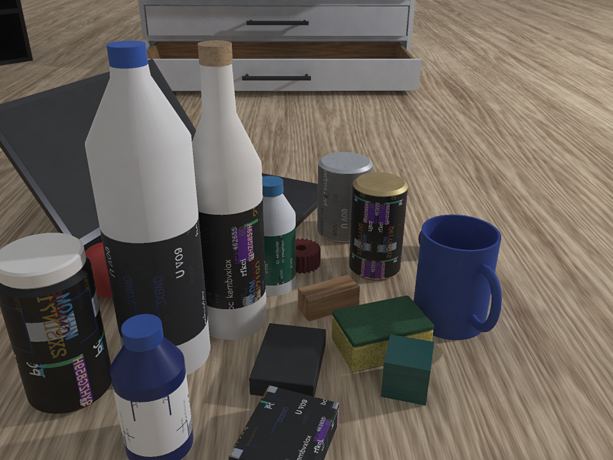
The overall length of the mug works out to 13.6 cm.
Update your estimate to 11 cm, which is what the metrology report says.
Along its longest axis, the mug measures 11 cm.
